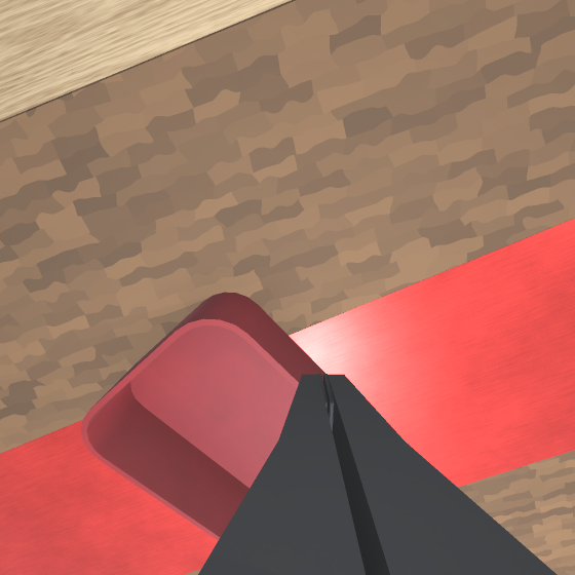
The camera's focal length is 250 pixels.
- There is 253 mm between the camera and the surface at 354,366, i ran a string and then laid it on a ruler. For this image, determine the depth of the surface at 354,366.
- 253 mm.
